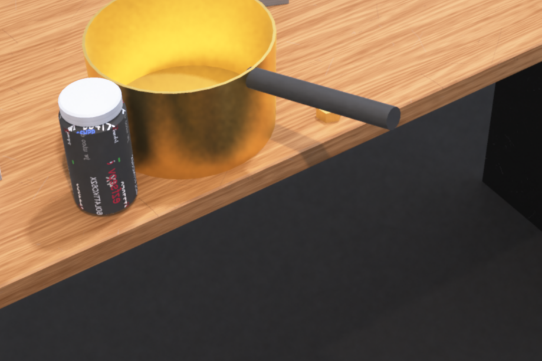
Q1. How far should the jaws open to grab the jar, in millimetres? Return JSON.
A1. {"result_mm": 63}

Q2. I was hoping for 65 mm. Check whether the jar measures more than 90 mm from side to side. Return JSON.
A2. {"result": false}

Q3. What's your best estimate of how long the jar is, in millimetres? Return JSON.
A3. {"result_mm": 138}

